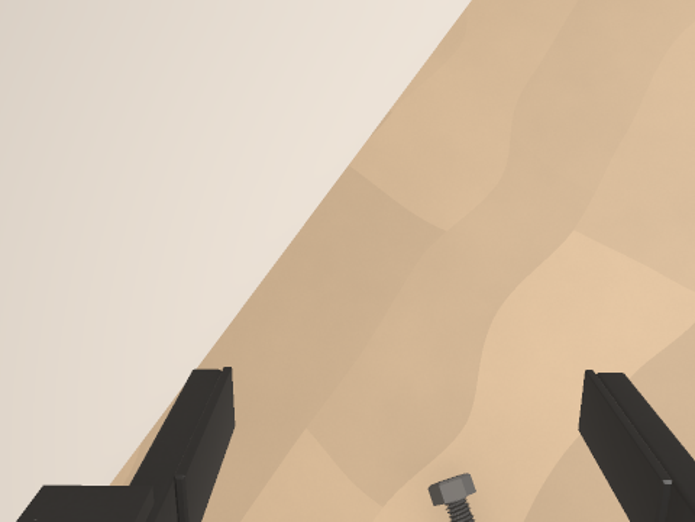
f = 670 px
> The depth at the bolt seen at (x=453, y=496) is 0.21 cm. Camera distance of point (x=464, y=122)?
About 0.26 meters.
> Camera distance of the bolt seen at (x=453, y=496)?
I think there's been a mix-up: it looks like 0.21 meters, not 0.21 cm.
